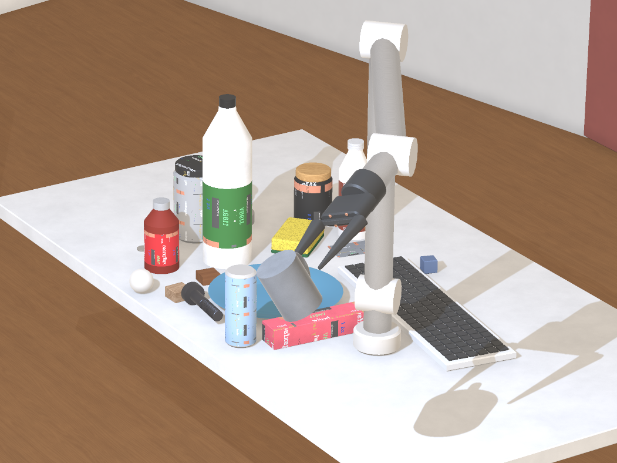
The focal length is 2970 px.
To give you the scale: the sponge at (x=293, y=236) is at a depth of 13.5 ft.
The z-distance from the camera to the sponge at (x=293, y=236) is 13.5 ft.
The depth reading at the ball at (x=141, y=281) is 13 ft.
